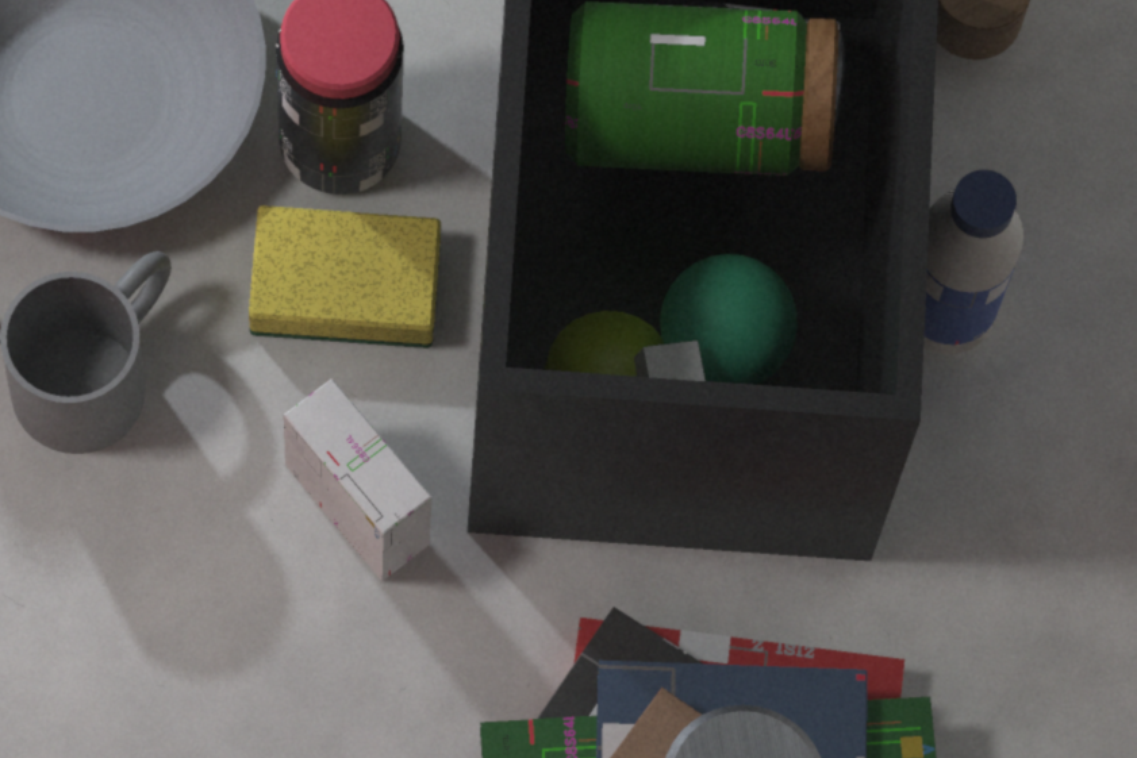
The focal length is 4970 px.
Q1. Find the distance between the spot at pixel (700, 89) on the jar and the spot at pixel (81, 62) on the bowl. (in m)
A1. 0.36 m

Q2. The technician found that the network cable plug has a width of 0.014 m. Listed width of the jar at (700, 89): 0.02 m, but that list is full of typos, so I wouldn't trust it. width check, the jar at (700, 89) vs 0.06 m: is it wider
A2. yes

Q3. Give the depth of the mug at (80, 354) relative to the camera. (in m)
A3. 2.48 m

